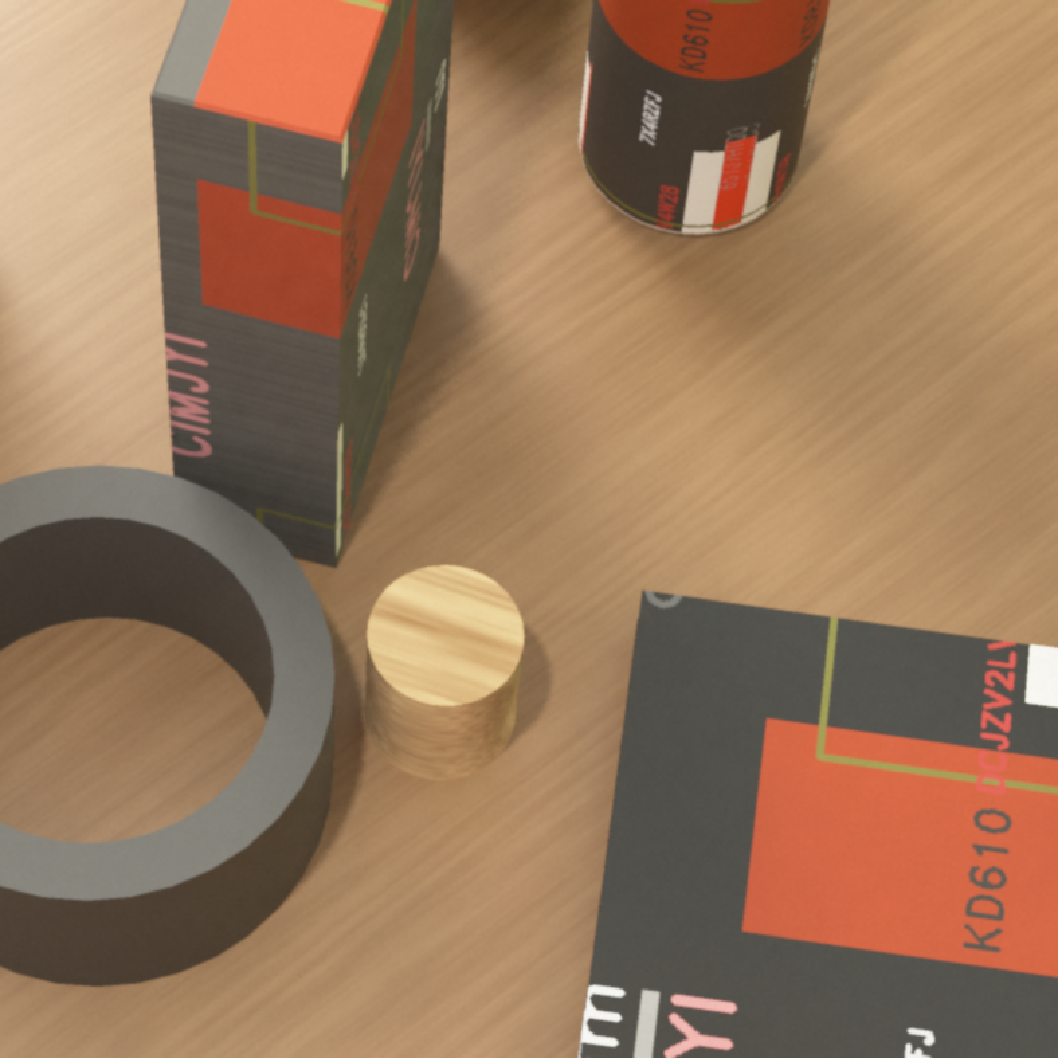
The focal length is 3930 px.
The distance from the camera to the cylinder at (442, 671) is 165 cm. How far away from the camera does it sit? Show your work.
Depth = 165.0 cm, as given
There's nothing to calculate: the depth is 165.0 cm.
